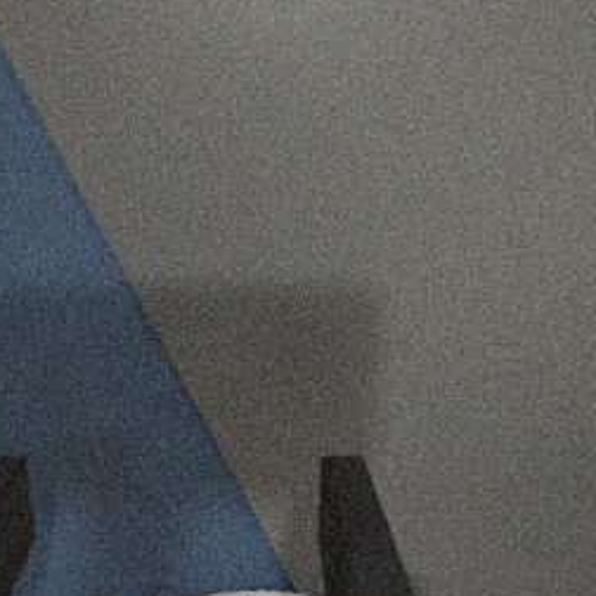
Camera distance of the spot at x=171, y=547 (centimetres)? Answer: 12.5 cm or so.
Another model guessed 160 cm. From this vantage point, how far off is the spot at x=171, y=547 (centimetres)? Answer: About 12.5 cm.
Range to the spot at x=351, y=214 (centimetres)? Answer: Roughly 10.6 cm.
